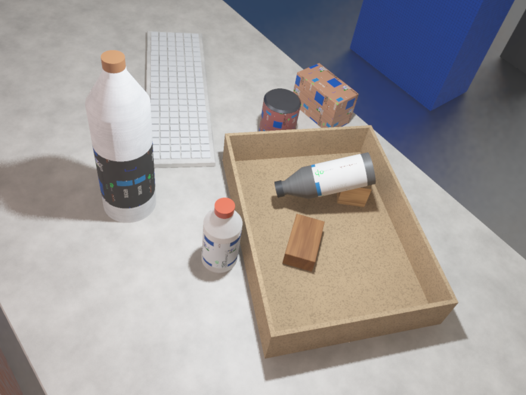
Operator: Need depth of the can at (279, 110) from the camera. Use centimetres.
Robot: 95.9
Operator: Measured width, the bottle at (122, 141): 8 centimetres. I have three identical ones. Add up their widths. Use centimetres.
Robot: 24
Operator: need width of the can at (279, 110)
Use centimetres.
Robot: 6.7
